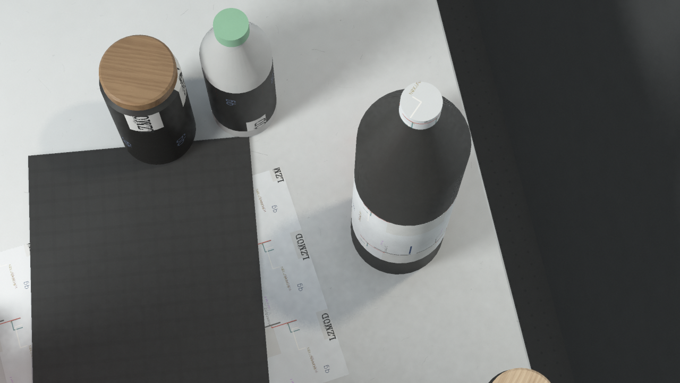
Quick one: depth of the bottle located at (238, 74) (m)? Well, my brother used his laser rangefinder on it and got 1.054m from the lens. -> The camera is separated from the bottle located at (238, 74) by 1.054m.
